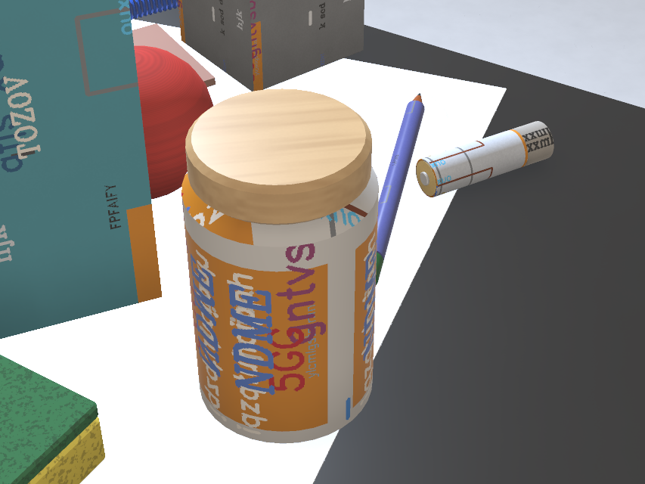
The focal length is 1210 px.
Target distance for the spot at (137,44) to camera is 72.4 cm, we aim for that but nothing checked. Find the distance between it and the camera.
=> Approx. 65.2 cm
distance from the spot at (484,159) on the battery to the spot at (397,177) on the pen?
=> Approx. 4 cm
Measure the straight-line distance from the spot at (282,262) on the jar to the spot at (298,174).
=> Approx. 2.9 cm
